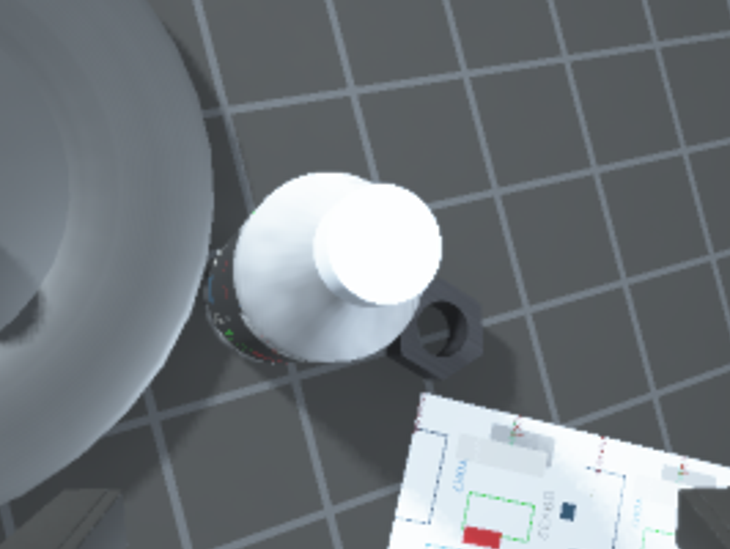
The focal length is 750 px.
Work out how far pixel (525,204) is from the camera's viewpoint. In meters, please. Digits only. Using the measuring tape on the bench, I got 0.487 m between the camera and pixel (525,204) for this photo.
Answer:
0.487
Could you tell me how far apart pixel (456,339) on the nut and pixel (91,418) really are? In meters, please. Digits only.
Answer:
0.205
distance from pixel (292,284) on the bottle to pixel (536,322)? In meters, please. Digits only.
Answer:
0.25
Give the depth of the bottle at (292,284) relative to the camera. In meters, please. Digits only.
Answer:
0.272
